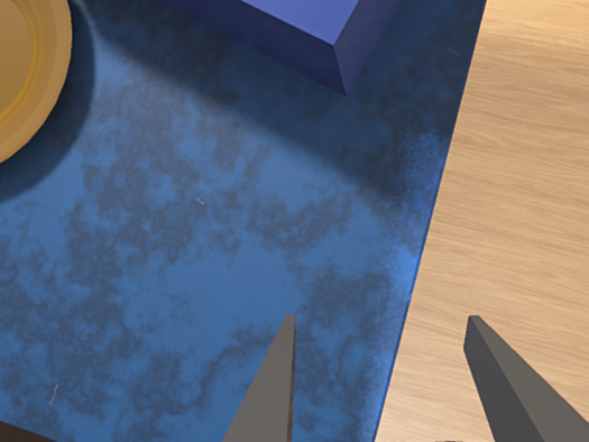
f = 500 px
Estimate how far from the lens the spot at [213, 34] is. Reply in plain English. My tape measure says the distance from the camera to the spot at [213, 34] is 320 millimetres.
The depth is 320 millimetres.
